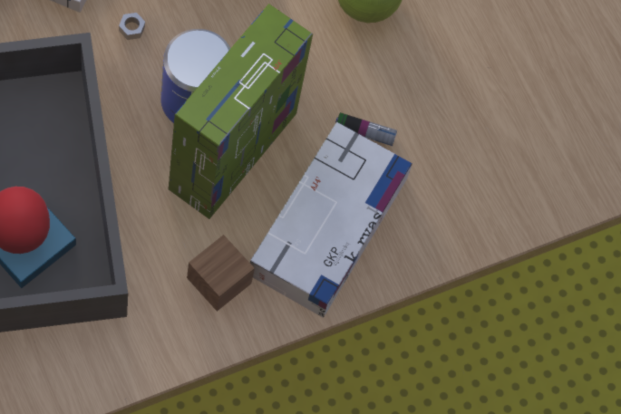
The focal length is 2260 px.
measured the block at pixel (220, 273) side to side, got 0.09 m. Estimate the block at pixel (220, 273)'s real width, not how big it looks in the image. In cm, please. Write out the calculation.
Real size ≈ 9.0 cm, as given
Answer: 9.0 cm
